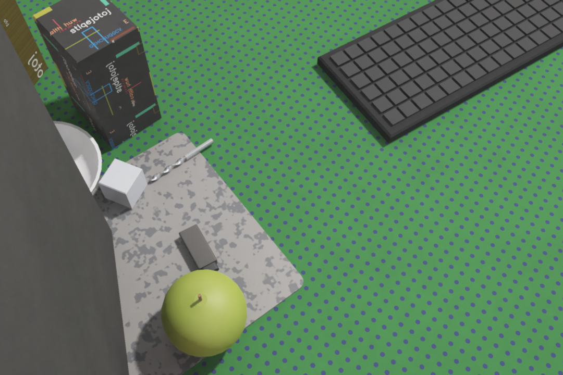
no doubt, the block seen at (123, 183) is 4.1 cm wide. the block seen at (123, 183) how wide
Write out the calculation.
Physical size = 4.1 cm (as stated)
So the width is 4.1 cm.
